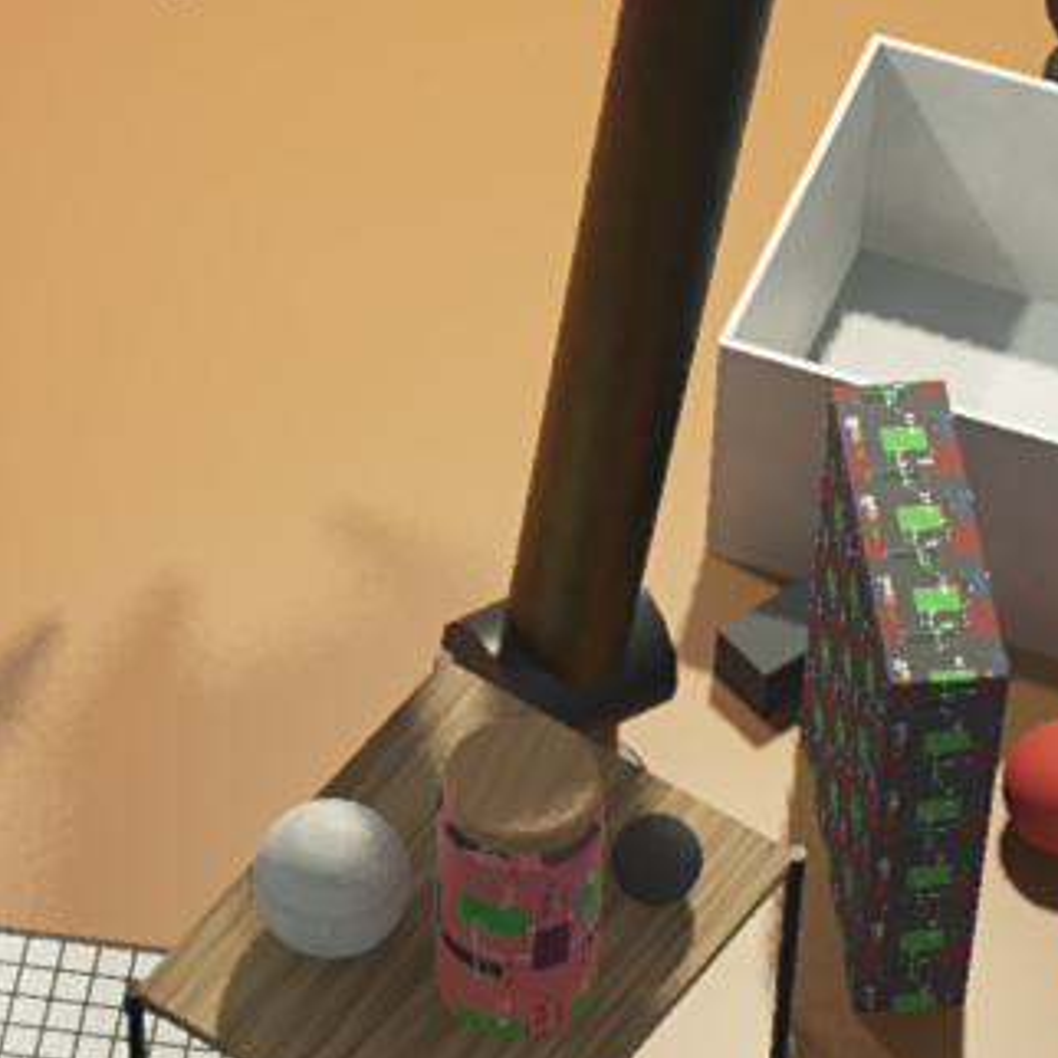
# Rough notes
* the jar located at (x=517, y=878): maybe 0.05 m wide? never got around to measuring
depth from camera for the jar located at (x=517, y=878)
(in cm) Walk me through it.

True size ~ 6.6 cm
Edge pixels: (439, 875), (600, 879)
Apparent size = sqrt((600 - 439)**2 + (879 - 875)**2) = 161 px
Focal length ~ 5470 px
Distance from the camera = focal length * true size / apparent size = 5470 * 6.6 / 161 = 224.2 cm
